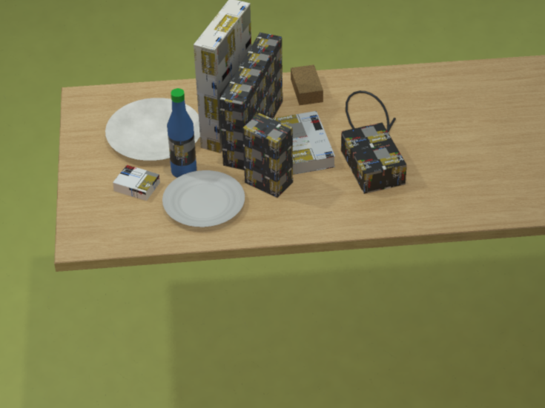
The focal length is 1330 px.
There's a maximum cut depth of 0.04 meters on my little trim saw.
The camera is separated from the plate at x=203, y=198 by 3 meters.
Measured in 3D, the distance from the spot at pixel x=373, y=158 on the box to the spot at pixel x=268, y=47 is 0.36 meters.
